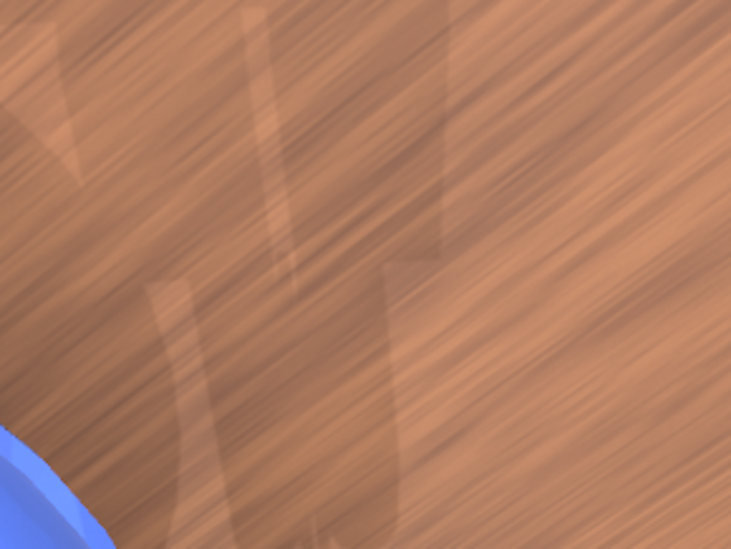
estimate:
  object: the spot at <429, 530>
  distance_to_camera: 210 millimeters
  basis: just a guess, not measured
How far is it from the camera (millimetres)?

167

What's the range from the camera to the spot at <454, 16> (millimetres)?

144

